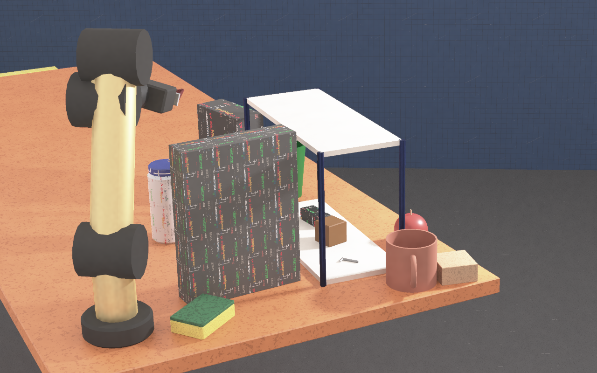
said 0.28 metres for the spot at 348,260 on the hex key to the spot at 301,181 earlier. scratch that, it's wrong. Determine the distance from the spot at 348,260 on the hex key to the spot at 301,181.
It's about 0.37 metres.
